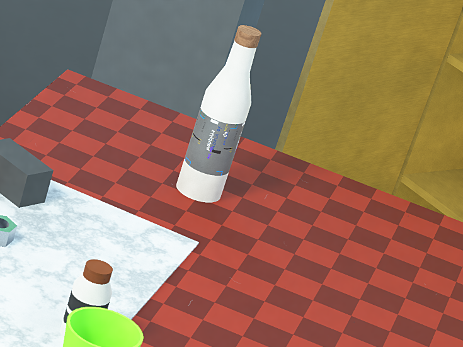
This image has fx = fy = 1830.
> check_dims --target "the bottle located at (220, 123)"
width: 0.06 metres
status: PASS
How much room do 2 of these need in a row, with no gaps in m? 0.12 metres
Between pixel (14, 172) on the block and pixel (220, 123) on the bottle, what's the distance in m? Approx. 0.29 metres
